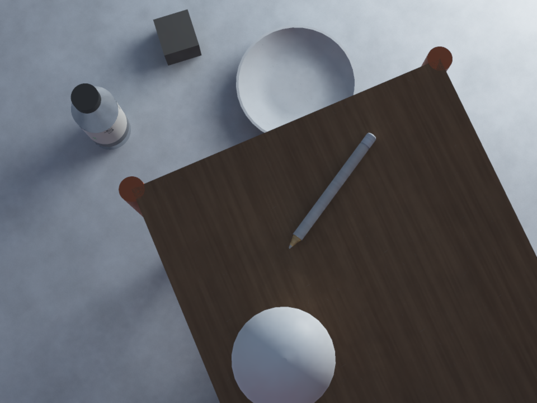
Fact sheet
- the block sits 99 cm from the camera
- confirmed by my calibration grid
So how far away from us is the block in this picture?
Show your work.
Depth ~ 99.0 cm (as stated)
There's nothing to calculate: the depth is 99.0 cm.
